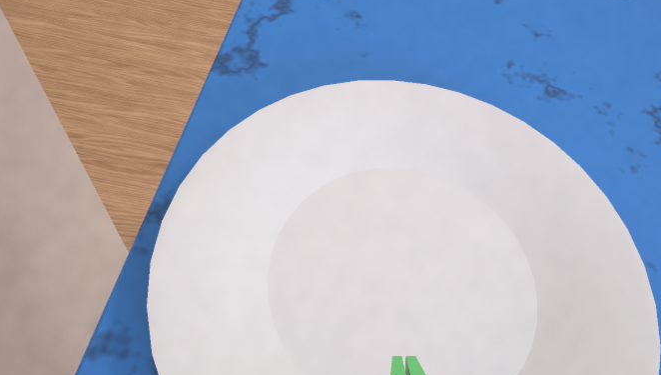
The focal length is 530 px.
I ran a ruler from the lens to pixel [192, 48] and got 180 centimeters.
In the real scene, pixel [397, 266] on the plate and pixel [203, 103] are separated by 17 centimeters, point to point.
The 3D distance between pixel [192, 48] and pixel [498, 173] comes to 163 centimeters.
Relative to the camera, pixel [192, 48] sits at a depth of 180 centimeters.
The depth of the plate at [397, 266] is 31 centimeters.
